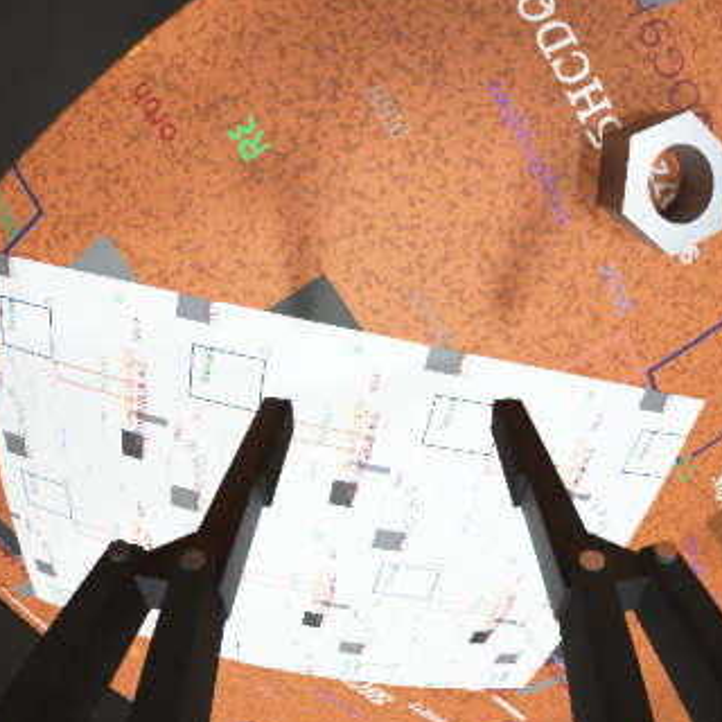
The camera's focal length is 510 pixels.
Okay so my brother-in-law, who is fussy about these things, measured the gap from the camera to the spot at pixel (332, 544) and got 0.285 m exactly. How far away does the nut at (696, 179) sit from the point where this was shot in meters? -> about 0.179 m
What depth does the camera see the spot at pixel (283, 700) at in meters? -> about 0.374 m
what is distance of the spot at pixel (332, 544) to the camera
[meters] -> 0.285 m
